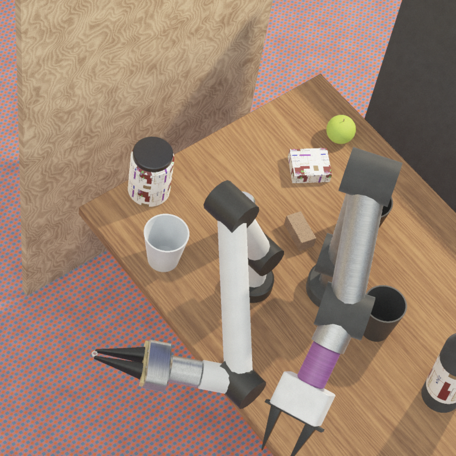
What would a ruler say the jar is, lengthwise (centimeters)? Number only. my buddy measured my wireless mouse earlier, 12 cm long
15
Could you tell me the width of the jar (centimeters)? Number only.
9
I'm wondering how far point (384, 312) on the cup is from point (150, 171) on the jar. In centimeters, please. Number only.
55
